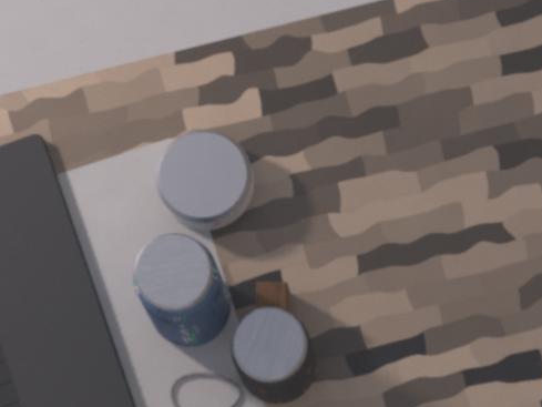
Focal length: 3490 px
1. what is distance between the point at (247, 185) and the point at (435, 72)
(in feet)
0.7 feet.
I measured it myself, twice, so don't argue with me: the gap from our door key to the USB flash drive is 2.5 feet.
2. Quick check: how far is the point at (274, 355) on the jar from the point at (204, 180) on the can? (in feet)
0.6 feet.
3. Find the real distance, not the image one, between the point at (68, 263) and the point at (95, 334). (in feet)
0.2 feet.
